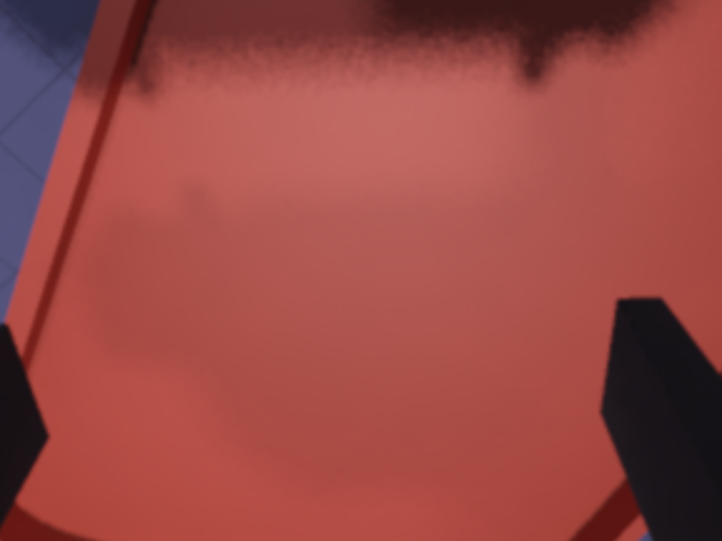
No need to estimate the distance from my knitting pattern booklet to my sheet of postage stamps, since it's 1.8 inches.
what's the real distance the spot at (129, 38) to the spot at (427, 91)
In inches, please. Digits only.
2.7
